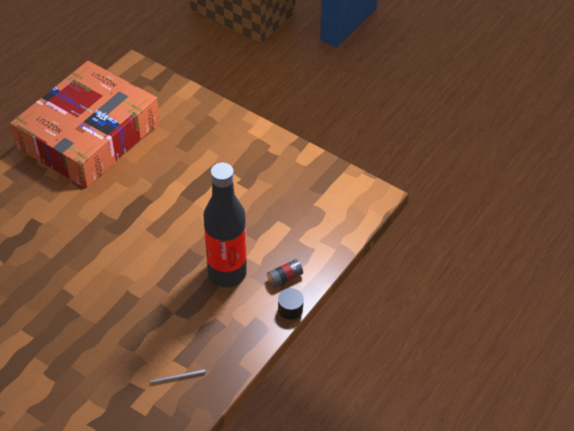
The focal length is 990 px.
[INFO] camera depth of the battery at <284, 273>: 1.49 meters.
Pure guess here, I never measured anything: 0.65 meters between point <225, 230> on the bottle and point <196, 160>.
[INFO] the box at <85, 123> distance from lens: 1.63 meters.
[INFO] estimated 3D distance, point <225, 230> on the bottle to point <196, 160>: 0.3 meters.
